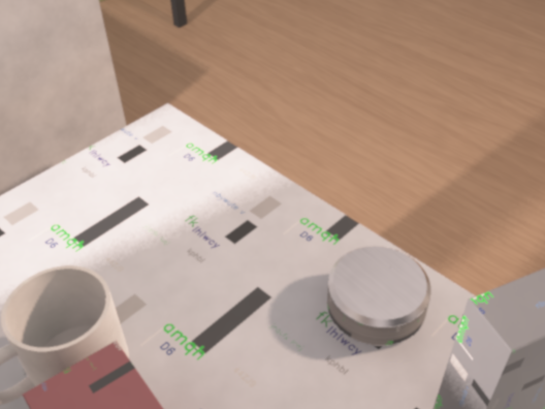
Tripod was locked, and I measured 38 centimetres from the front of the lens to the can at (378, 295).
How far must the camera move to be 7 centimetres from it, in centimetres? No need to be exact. 31 centimetres
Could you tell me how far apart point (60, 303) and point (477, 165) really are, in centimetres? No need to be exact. 119 centimetres
